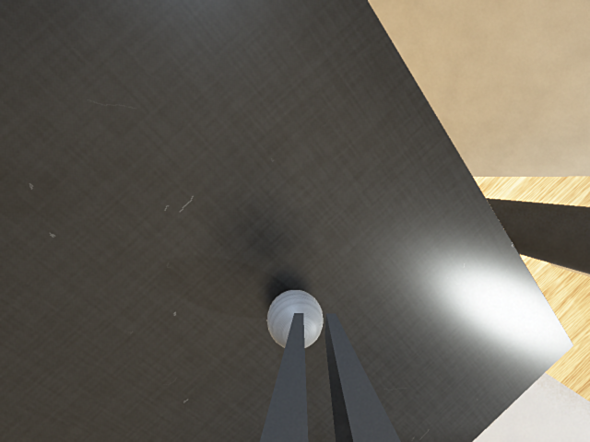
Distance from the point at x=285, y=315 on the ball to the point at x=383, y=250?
Approx. 104mm.
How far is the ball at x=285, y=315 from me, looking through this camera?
Approx. 167mm.
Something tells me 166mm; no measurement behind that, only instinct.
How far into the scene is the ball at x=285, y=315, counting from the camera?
Approx. 167mm.
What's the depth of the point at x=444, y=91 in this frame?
Approx. 549mm.
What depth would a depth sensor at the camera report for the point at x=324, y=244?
Approx. 202mm.
